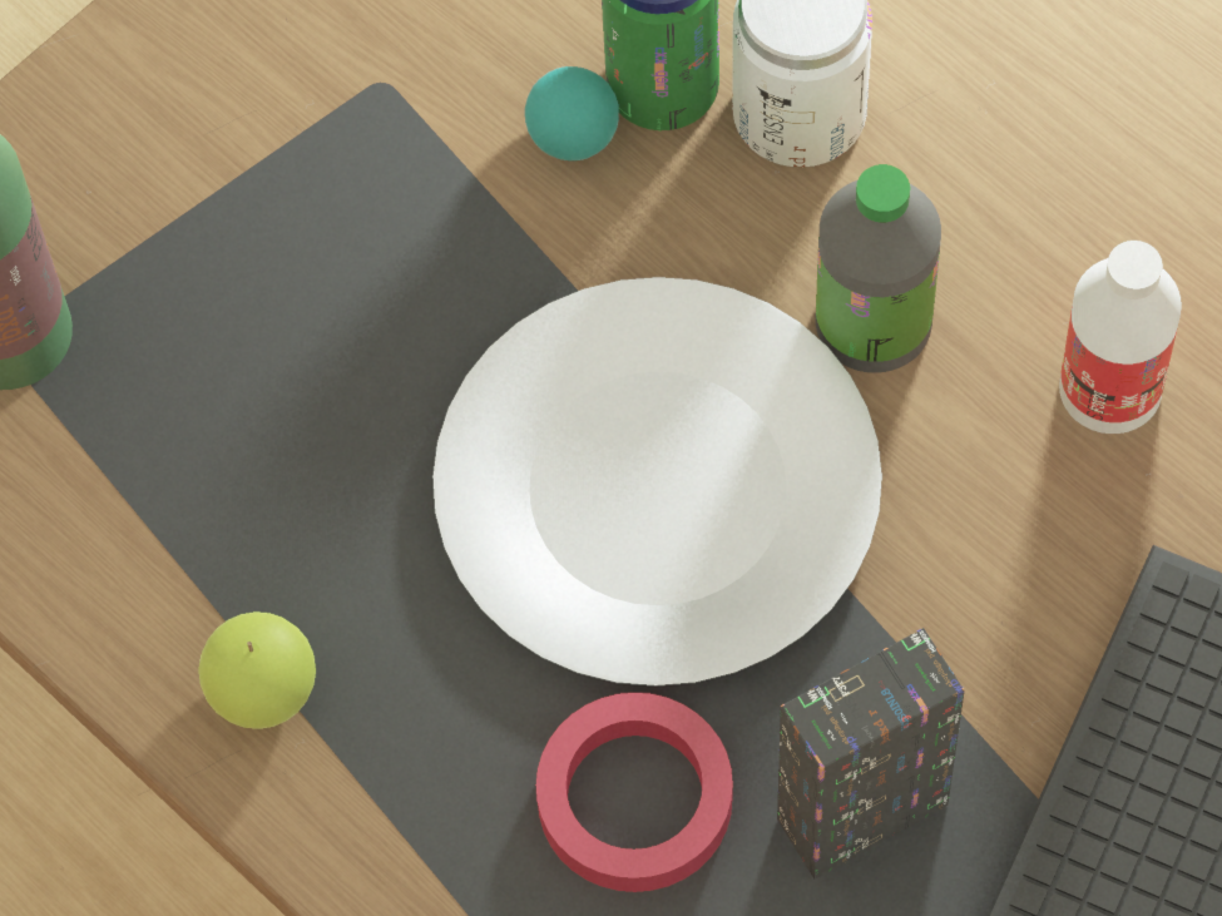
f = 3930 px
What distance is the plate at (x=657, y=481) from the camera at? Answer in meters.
2.3 meters

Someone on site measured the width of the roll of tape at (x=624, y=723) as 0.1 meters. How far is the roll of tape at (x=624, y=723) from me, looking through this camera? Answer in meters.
2 meters

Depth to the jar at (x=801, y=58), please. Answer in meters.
2.1 meters

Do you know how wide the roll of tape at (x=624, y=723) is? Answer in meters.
0.1 meters

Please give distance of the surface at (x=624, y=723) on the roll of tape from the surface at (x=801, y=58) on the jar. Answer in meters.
0.4 meters

